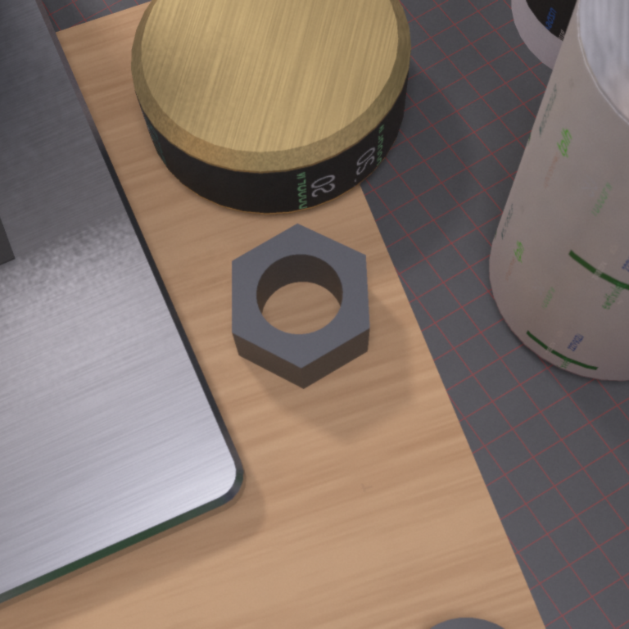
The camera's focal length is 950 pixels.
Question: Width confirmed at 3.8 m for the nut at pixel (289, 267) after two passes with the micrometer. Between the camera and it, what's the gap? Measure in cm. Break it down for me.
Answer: 3.8 m can't be right, so I'll go by the picture.
Physical span ~ 3.8 cm
Opposite edges: (232, 306), (368, 306)
Span in pixels = 368 - 232 = 136 px
Distance from the camera = focal length * physical span / span in pixels = 950 * 3.8 / 136 = 26.5 cm
